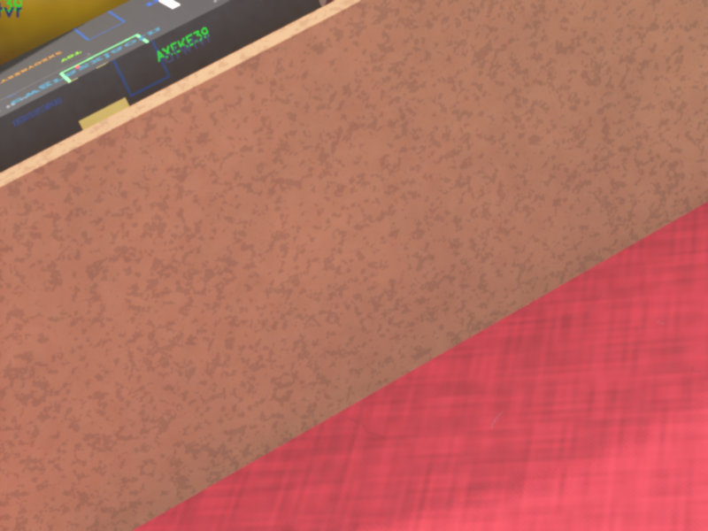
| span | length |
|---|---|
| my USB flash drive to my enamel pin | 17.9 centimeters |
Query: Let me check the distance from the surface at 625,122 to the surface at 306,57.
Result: About 11 centimeters.
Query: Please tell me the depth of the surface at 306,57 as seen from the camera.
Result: About 40.2 centimeters.
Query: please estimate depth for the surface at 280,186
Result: About 41.8 centimeters.
